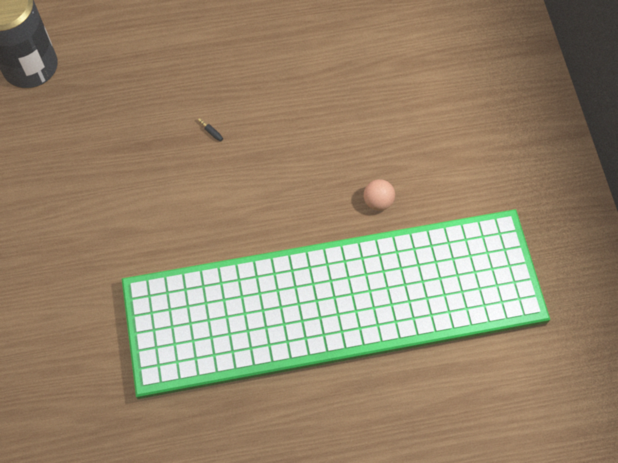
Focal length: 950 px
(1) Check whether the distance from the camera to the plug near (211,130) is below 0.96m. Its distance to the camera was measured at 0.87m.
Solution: Yes.
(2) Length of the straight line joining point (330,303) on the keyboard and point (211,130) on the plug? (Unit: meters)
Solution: Roughly 0.2m.
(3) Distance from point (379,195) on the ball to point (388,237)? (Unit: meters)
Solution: Roughly 0.04m.
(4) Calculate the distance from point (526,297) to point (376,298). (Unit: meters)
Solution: Roughly 0.13m.
